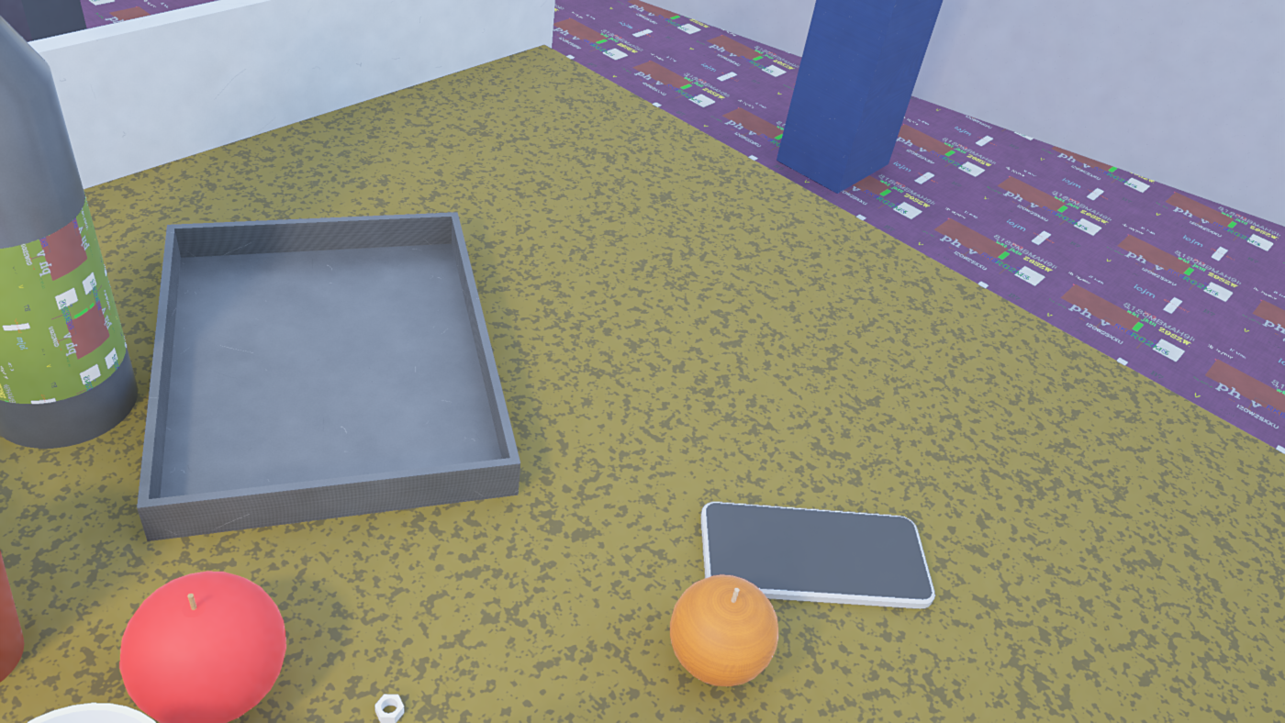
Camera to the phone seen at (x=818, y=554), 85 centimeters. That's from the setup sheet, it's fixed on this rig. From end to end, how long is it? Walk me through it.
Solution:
Distance ~ 85.0 cm (your figure)
Edge pixels: (703, 547), (927, 564)
Size in the image = sqrt((927 - 703)**2 + (564 - 547)**2) = 225 px
Focal length ~ 1010 px
True size = distance * size in the image / focal length = 85.0 * 225 / 1010 = 18.9 cm
